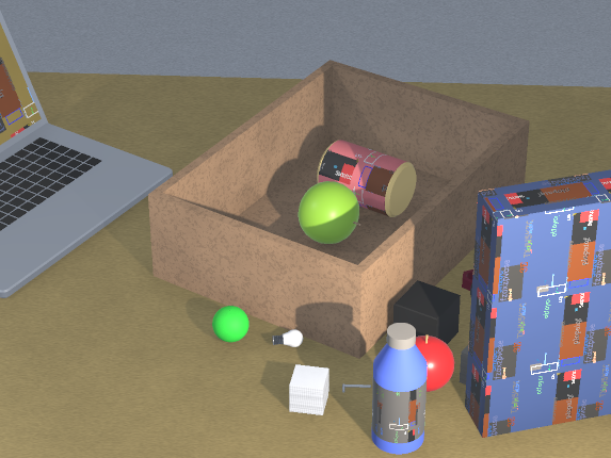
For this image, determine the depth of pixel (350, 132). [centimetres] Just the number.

238

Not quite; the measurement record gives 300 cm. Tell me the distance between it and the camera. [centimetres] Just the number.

300

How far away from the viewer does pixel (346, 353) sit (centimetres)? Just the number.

254

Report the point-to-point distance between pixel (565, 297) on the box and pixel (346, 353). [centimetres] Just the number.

39

